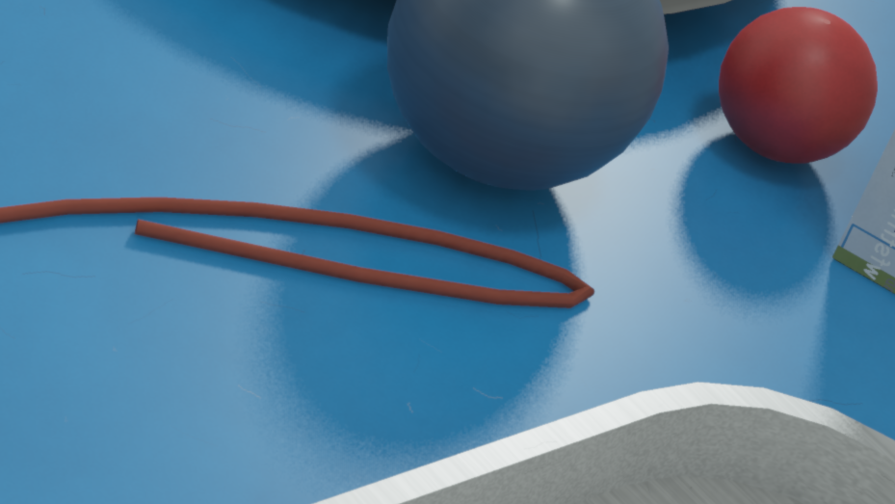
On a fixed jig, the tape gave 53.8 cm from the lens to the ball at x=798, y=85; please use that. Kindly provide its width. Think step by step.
Depth = 53.8 cm (your figure)
Opposite edges: (742, 29), (853, 140)
Span in the image = √((853 − 742)² + (140 − 29)²) = 157 px
Focal length ≈ 2820 px
Actual span = depth × span in the image ÷ focal length = 53.8 × 157 ÷ 2820 = 3.0 cm
